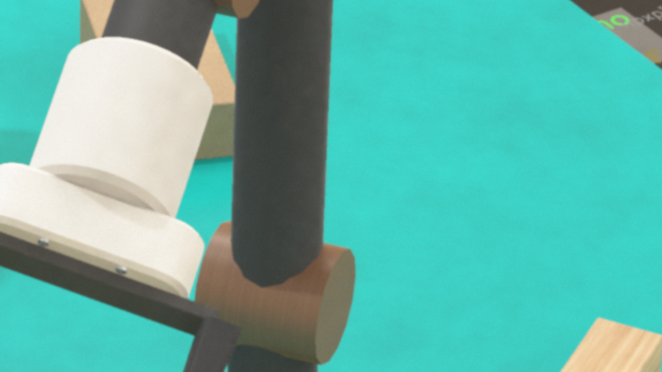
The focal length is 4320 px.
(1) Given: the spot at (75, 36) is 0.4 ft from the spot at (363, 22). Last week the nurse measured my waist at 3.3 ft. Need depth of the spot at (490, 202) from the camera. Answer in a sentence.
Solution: It's 5.6 ft away.
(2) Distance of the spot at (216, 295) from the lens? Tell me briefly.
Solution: 5 ft.
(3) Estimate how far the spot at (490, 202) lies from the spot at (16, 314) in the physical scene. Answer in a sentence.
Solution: It comes to 0.7 ft.
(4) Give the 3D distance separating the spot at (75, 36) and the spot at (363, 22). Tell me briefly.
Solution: Straight line: 0.4 ft.
